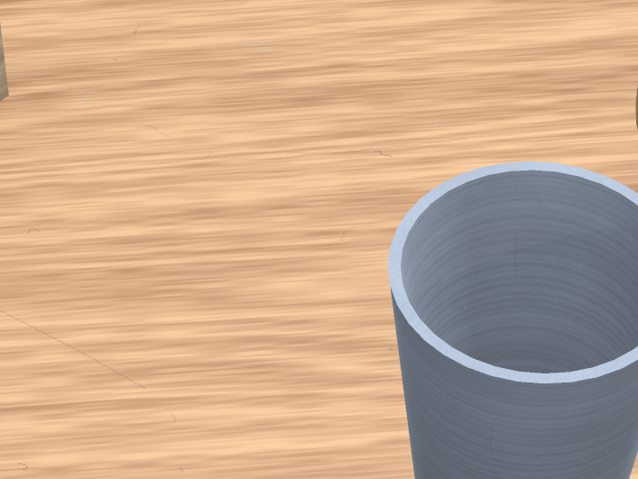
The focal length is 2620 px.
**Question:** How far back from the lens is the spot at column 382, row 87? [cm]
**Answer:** 80.6 cm

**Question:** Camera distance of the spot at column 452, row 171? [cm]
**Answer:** 78.1 cm

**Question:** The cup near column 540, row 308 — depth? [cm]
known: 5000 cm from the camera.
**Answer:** Roughly 66.9 cm. The 5000 cm figure must have the wrong number or unit.

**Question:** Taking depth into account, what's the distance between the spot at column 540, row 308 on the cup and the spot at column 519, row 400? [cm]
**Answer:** 7.2 cm

